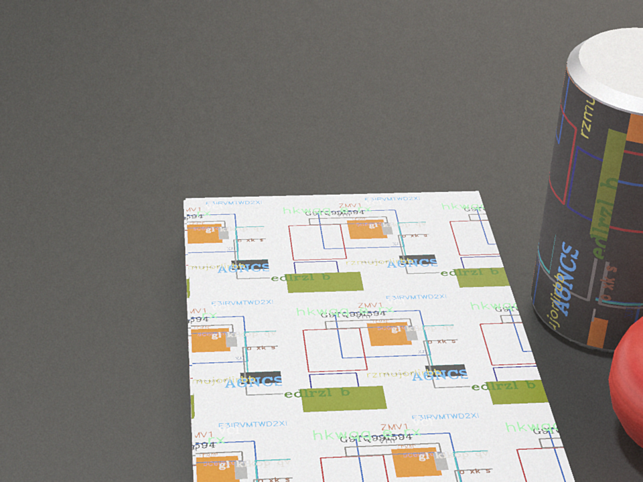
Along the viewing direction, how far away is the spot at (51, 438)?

54.7 centimetres

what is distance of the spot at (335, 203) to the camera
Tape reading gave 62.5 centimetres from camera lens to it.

62.5 centimetres

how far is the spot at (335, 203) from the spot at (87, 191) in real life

11.9 centimetres

